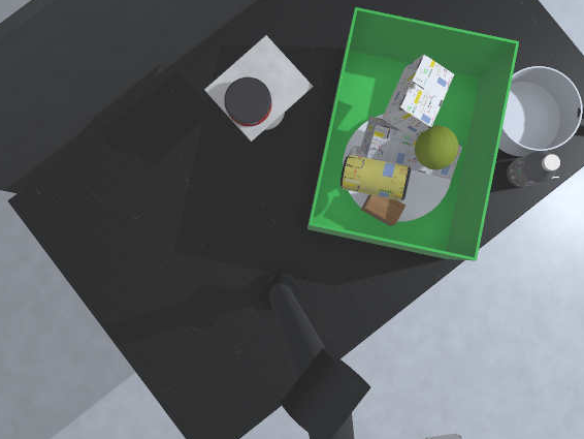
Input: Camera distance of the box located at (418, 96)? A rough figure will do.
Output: It's 1.07 metres away.
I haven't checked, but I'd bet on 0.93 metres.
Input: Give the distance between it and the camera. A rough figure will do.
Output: 1.07 metres from the camera.
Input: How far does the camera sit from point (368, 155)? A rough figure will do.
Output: 1.15 metres, roughly.
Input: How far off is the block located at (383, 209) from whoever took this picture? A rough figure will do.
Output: Looks like 1.22 metres.
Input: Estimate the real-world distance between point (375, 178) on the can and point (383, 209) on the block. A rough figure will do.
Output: approx 0.13 metres
